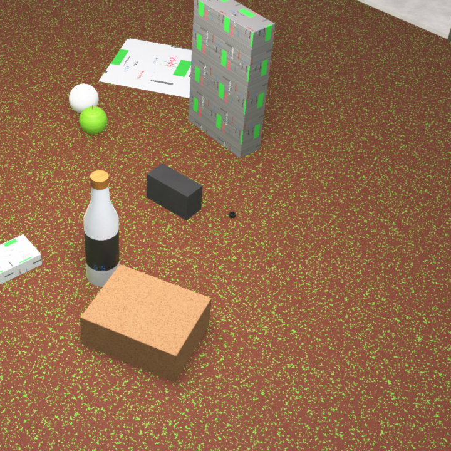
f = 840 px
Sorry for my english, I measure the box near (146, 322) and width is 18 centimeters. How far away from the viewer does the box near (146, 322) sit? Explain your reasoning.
Real span ≈ 18.0 cm, as given
Opposite edges: (94, 299), (198, 342)
Span in pixels = √((198 − 94)² + (342 − 299)²) = 113 px
Depth = focal length × real span / span in pixels = 840 × 18.0 / 113 = 133.8 cm
